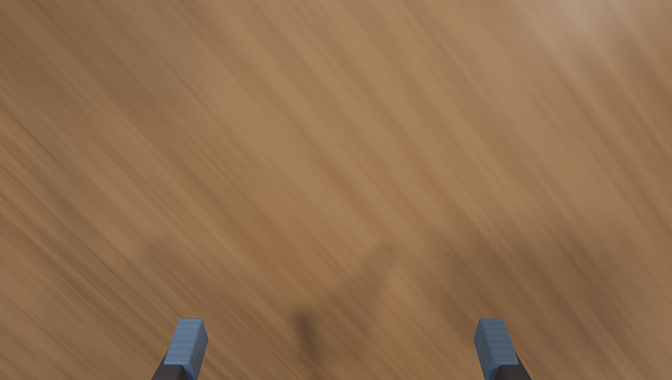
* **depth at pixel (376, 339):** 23 cm
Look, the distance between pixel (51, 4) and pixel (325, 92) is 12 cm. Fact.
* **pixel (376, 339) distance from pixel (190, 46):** 16 cm
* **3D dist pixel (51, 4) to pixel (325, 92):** 12 cm
